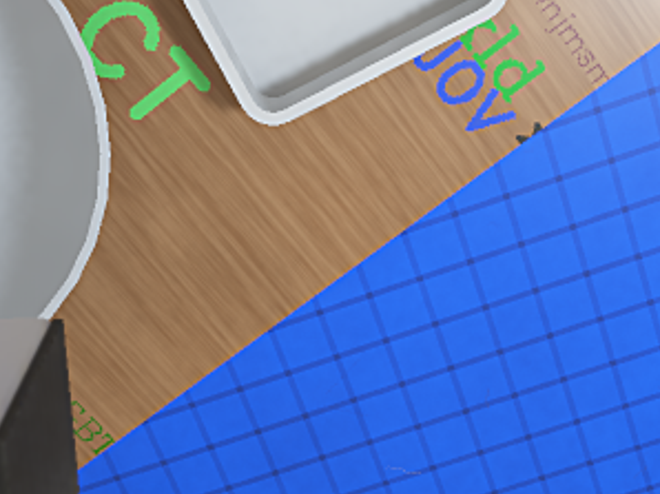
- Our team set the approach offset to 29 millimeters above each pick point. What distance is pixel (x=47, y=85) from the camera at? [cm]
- 35.4 cm
